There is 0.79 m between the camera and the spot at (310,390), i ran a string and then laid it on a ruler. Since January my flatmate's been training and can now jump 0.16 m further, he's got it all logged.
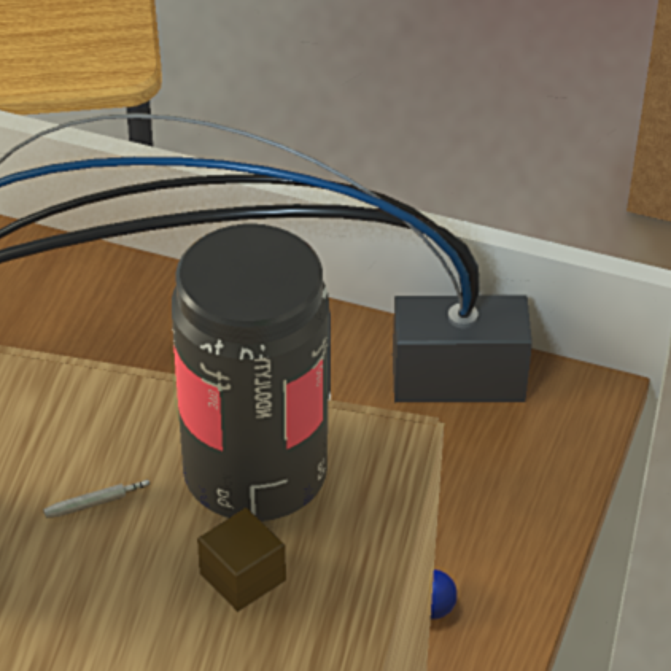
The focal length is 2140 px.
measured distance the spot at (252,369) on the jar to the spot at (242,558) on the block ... 0.075 m
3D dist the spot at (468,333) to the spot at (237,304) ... 0.663 m
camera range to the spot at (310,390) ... 0.79 m
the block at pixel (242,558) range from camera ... 0.792 m
